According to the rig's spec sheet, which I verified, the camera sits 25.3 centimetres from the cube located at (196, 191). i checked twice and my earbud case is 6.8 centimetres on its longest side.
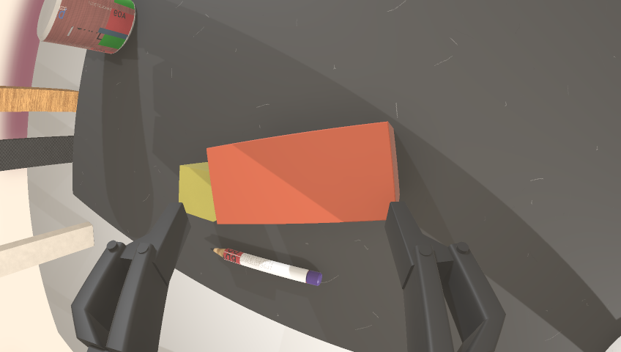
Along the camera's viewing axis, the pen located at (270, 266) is 27.5 centimetres out.
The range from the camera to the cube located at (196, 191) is 25.3 centimetres.
